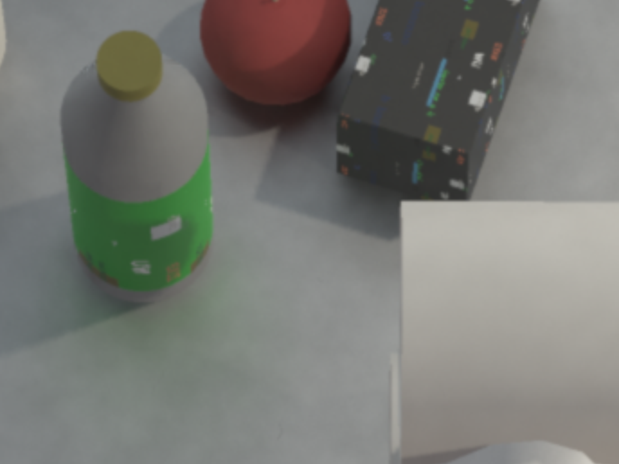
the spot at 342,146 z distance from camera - 9 feet
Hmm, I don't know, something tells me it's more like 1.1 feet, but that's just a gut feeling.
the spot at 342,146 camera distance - 9 feet
